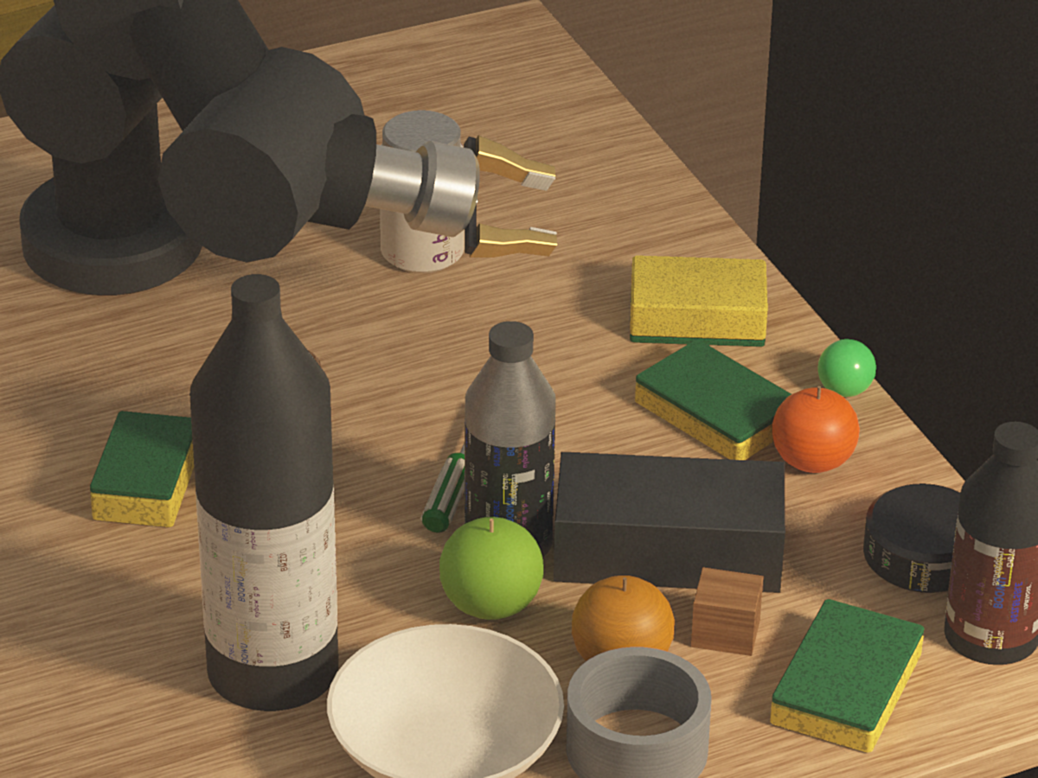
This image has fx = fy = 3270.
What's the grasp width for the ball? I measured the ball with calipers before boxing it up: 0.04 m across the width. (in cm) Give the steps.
Actual span ≈ 4.0 cm, as given
No estimate is needed, so the answer is 4.0 cm.
